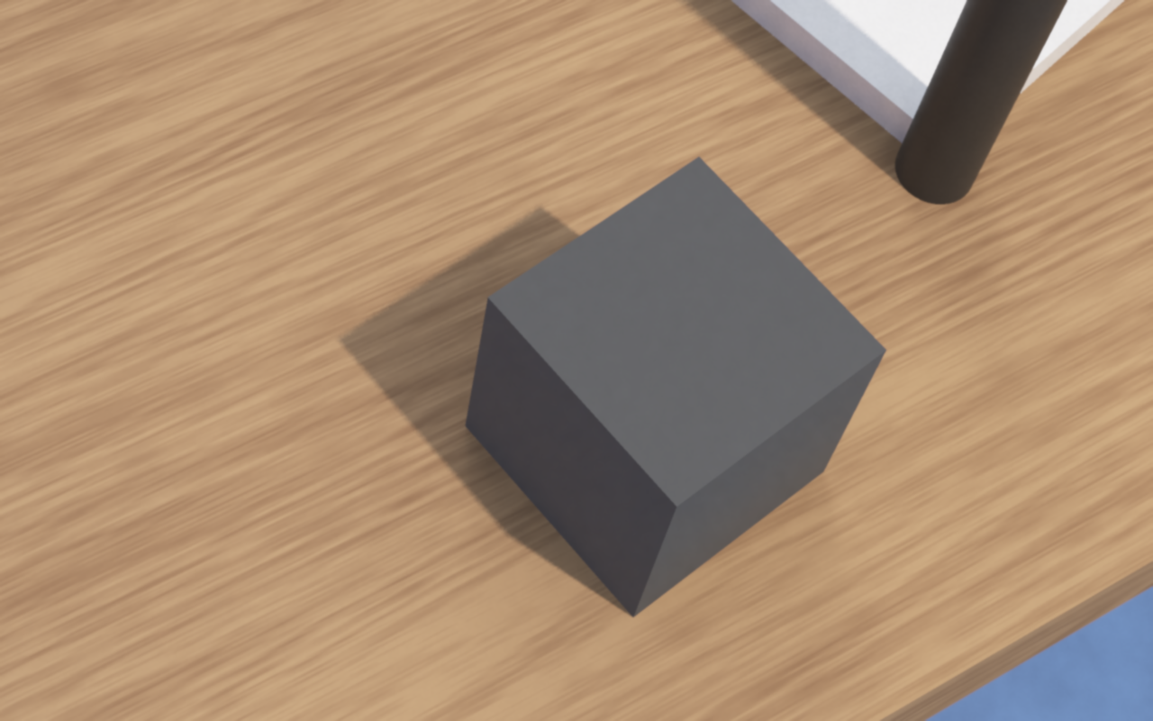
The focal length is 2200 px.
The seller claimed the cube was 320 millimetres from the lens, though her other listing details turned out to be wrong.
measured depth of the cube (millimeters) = 346
